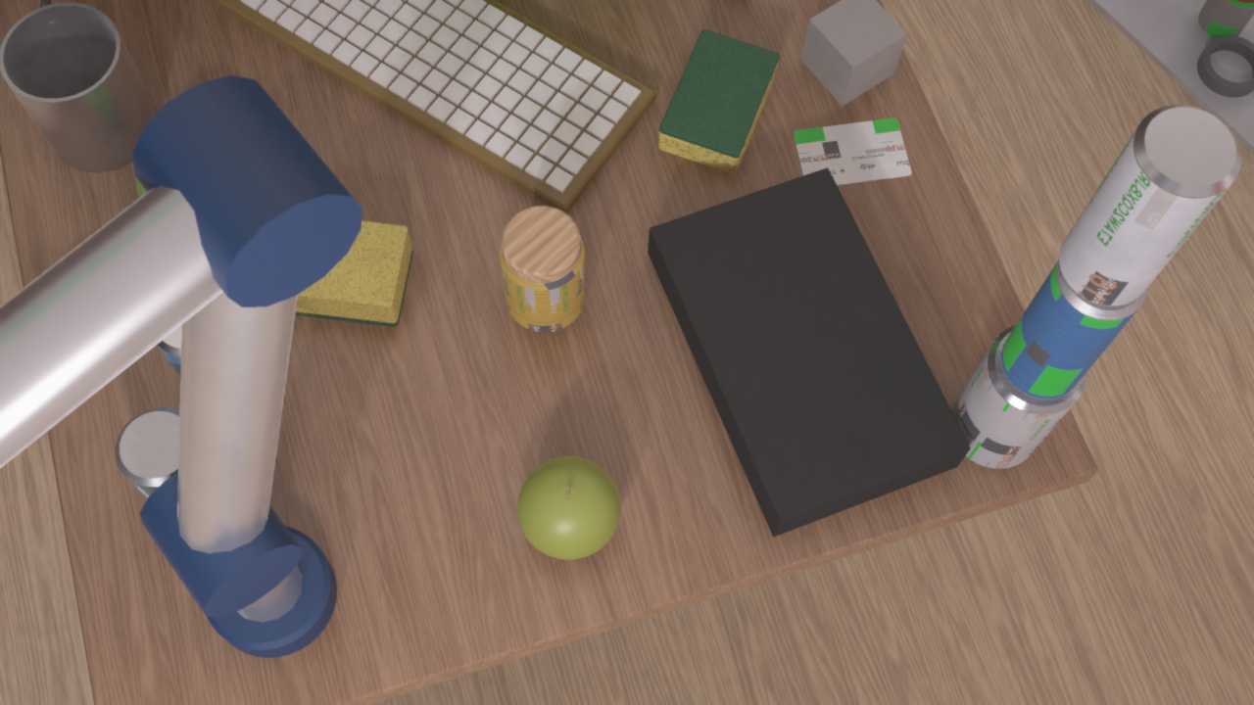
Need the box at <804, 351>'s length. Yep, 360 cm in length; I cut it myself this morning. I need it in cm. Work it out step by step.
360 cm can't be right, so I'll go by the picture.
Distance ≈ 104.8 cm
Endpoints: (741, 197), (874, 498)
Apparent size = sqrt((874 - 741)^2 + (498 - 197)^2) = 329 px
Focal length ≈ 1440 px
True size = distance * apparent size / focal length = 104.8 * 329 / 1440 = 23.9 cm
